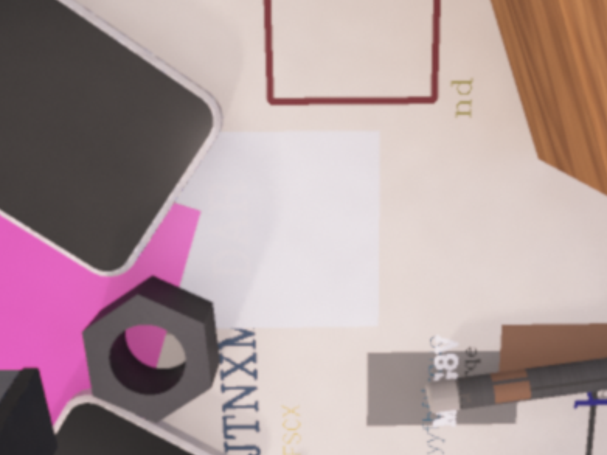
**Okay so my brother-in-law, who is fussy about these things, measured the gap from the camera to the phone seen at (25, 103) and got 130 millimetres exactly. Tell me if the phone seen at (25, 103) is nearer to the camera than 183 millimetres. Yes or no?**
Yes

